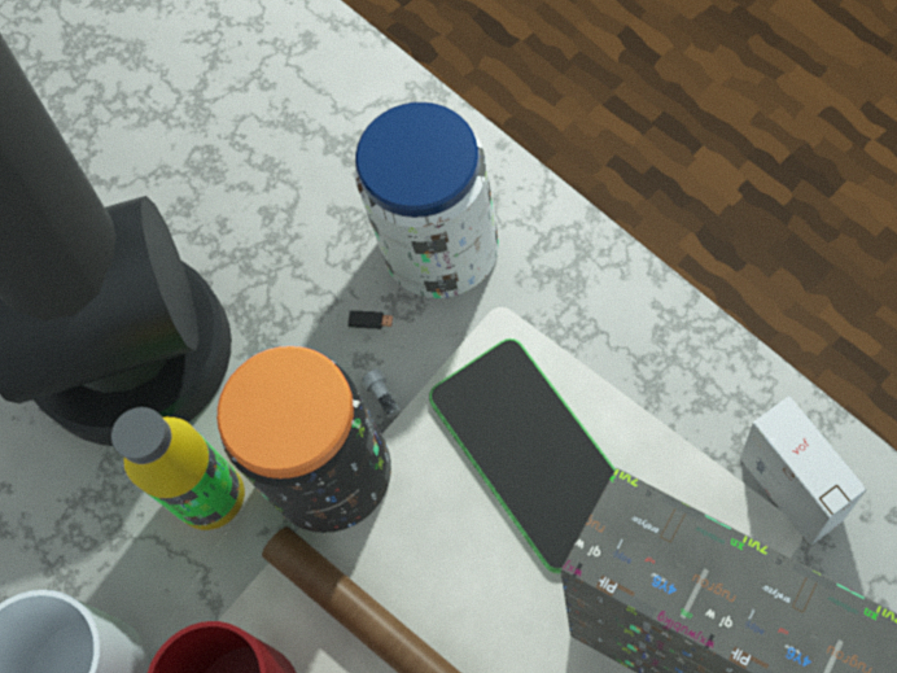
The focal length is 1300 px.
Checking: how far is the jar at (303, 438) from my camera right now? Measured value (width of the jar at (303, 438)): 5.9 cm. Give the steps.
Actual size ≈ 5.9 cm (given)
Edges: (256, 488), (355, 389)
Size in pixels = √((355 − 256)² + (488 − 389)²) = 140 px
Distance from the camera = focal length × actual size / size in pixels = 1300 × 5.9 / 140 = 54.8 cm
